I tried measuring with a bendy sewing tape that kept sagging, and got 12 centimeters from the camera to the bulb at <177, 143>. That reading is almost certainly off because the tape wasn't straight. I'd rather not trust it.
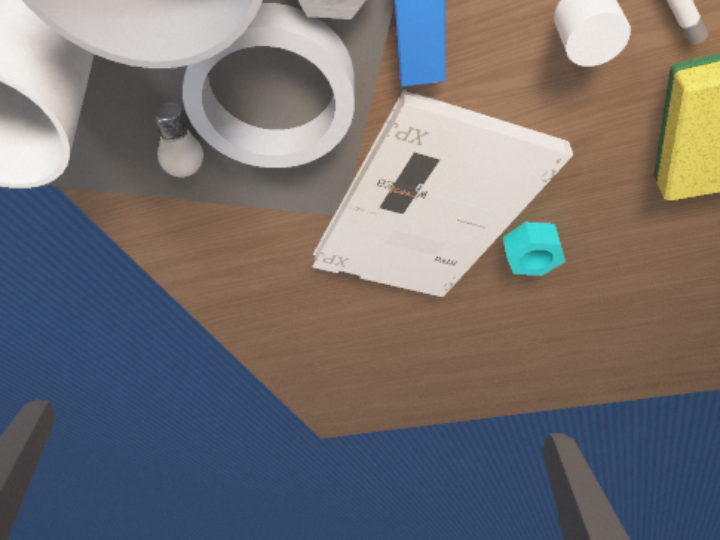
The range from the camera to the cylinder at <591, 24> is 29.5 centimeters.
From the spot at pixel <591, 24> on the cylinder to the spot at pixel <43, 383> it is 232.5 centimeters.
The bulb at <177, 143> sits 35.4 centimeters from the camera.
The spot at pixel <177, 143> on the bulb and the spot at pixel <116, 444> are 263.8 centimeters apart.
